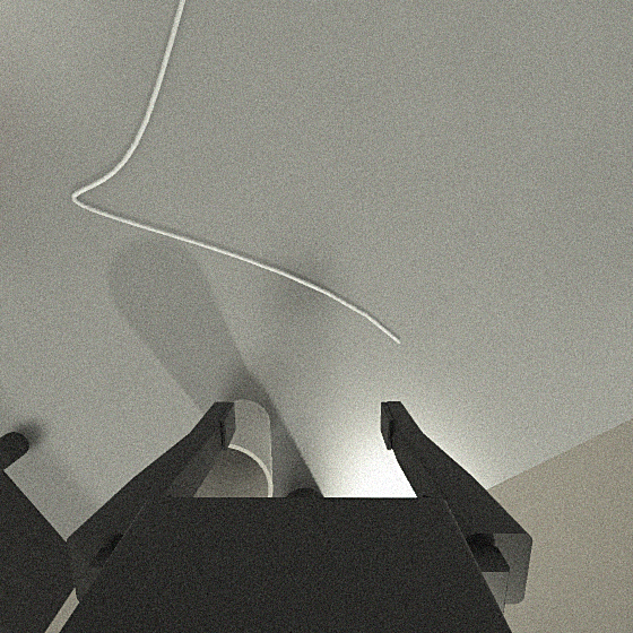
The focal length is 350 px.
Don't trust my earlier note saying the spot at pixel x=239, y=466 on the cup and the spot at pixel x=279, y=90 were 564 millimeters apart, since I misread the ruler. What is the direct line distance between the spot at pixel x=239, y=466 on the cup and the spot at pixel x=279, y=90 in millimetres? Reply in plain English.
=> Approximately 316 millimeters.
